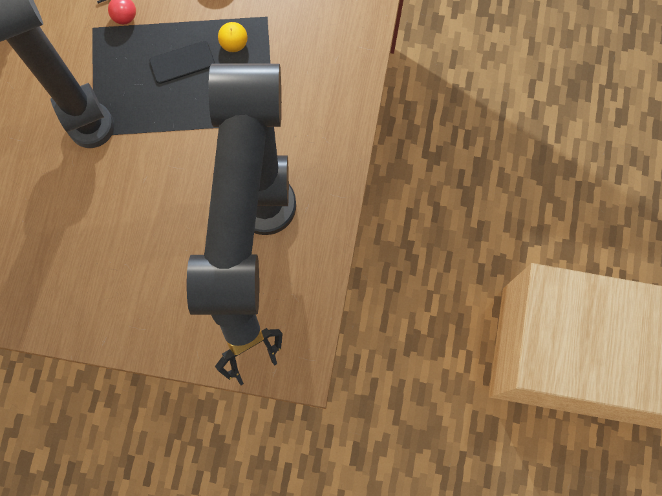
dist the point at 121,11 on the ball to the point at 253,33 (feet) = 1
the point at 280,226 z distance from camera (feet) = 6
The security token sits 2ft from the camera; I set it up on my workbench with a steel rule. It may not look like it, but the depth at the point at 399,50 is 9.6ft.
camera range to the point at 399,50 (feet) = 9.6
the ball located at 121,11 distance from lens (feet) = 6.3
